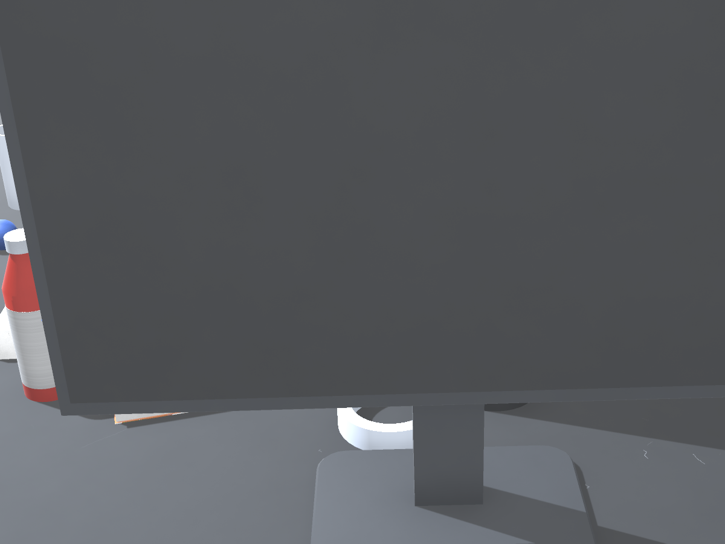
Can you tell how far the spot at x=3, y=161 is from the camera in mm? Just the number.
1442
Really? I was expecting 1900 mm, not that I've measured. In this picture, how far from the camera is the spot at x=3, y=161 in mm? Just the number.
1442
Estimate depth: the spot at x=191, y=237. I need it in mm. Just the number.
735
